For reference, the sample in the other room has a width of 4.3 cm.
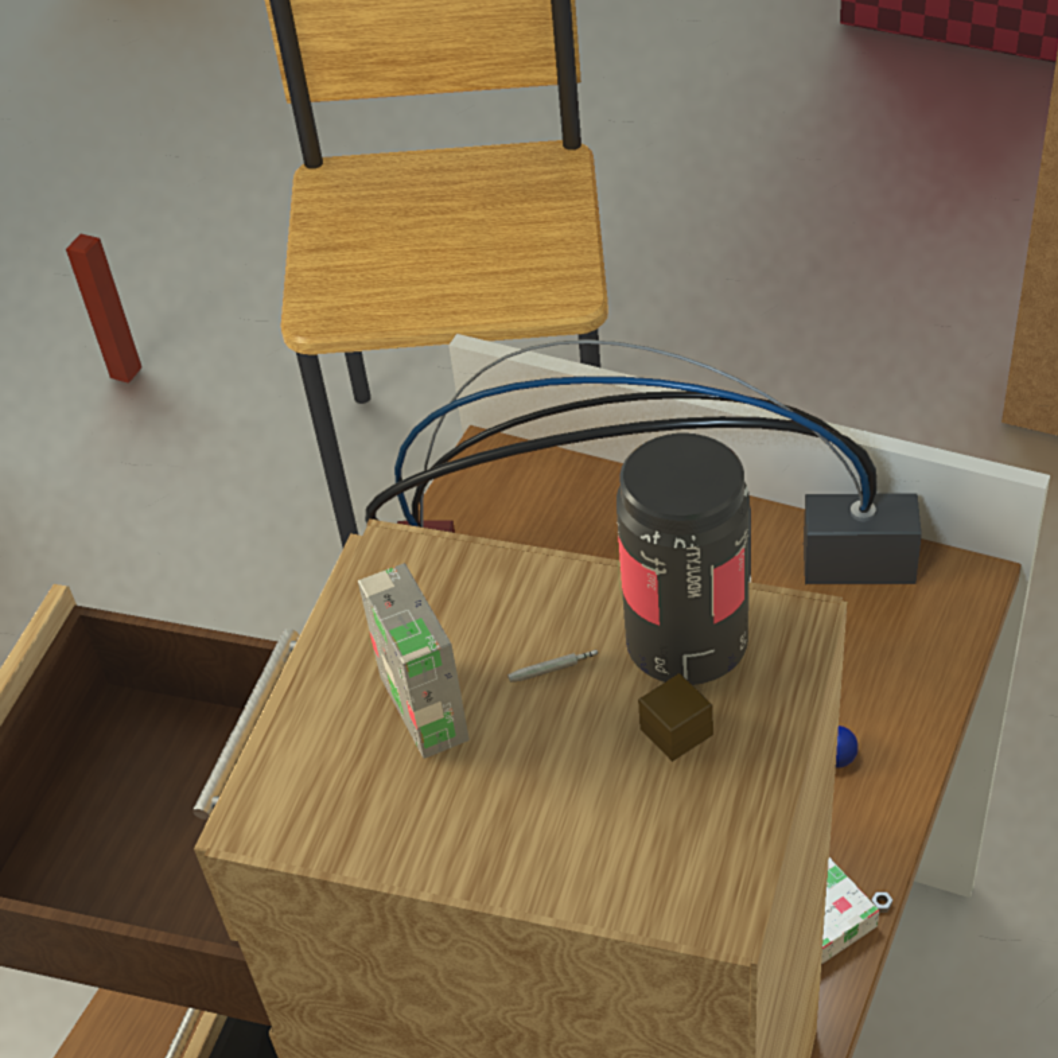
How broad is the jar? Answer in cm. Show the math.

Distance ~ 101.3 cm
Endpoints: (621, 559), (749, 559)
Span in the image = 749 - 621 = 128 px
Focal length ~ 1810 px
True span = distance * span in the image / focal length = 101.3 * 128 / 1810 = 7.2 cm
